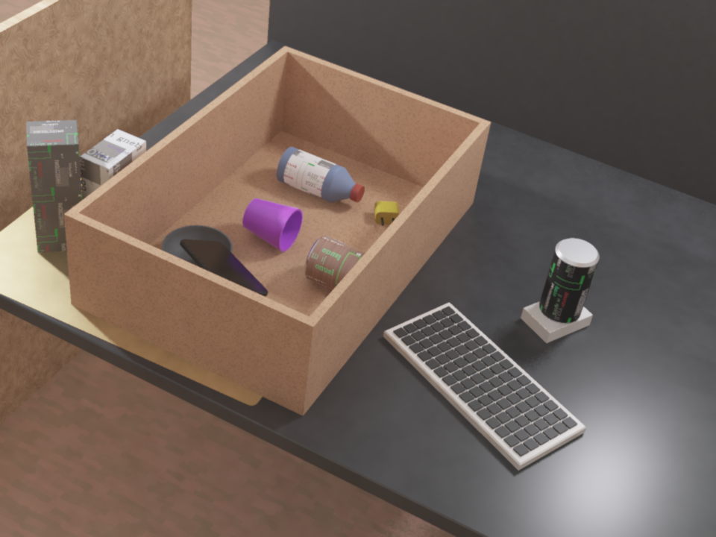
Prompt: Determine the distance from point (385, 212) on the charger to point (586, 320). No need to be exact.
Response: 0.4 metres

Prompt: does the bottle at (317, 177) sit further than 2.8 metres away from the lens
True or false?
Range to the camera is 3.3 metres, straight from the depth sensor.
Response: true

